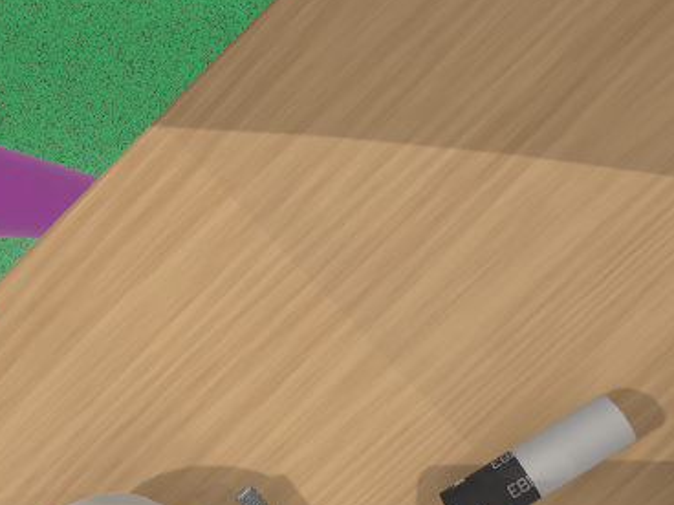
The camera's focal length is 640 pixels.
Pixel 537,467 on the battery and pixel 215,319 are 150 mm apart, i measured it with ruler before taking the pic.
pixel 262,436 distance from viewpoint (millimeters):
279
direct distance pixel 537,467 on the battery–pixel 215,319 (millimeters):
150
